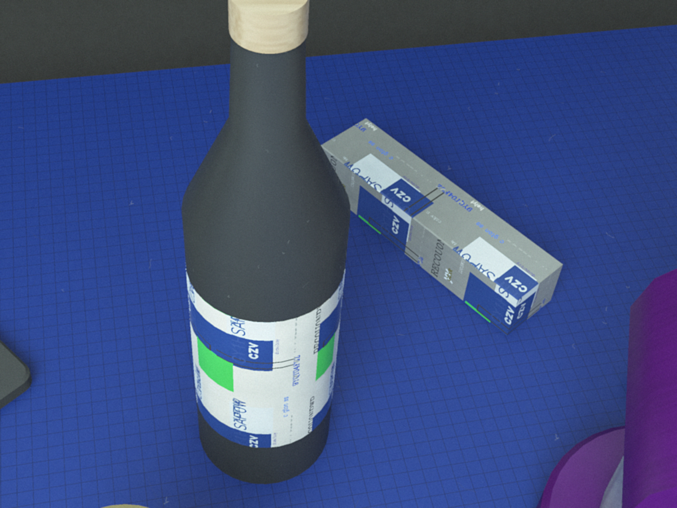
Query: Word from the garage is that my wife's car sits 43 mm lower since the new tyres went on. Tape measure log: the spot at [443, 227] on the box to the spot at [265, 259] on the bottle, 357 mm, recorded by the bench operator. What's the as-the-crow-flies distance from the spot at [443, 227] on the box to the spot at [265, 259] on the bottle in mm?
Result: 357 mm
